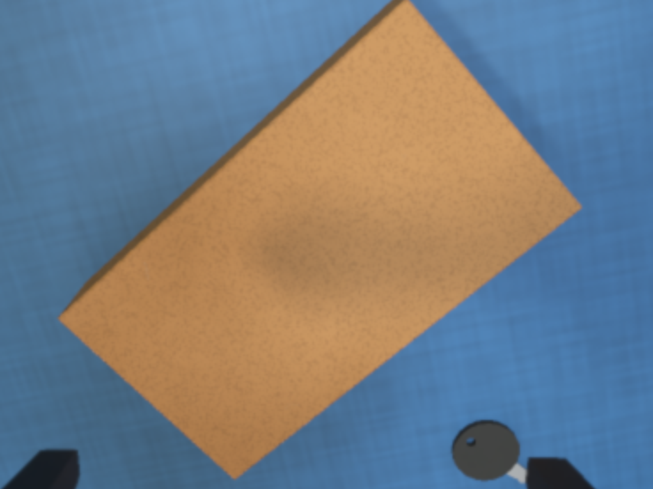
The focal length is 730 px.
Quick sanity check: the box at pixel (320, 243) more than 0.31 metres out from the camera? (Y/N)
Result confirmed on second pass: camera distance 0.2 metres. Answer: N.
